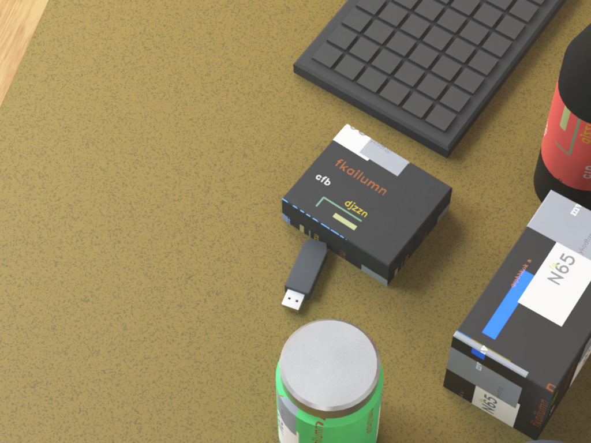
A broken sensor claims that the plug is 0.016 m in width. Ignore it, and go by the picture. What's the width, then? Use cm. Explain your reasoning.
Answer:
Depth ≈ 97.7 cm
Opposite edges: (291, 269), (317, 280)
Apparent span = √((317 − 291)² + (280 − 269)²) = 28 px
Focal length ≈ 1480 px
Real span = depth × apparent span / focal length = 97.7 × 28 / 1480 = 1.8 cm
